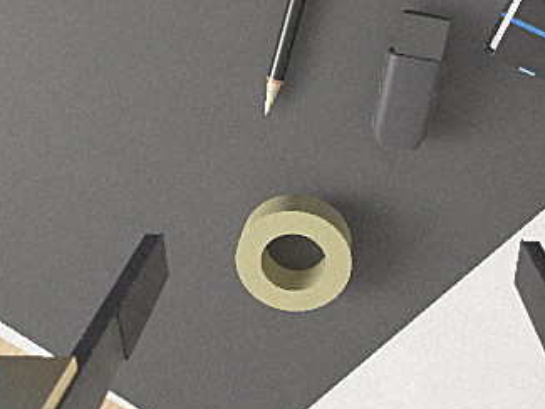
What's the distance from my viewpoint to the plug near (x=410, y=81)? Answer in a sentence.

It's 241 millimeters away.

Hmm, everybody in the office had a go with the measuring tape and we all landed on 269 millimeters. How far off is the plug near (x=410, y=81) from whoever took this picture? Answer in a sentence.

It's 269 millimeters, as stated.

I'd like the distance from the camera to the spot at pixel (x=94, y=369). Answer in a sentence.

That's 137 millimeters.

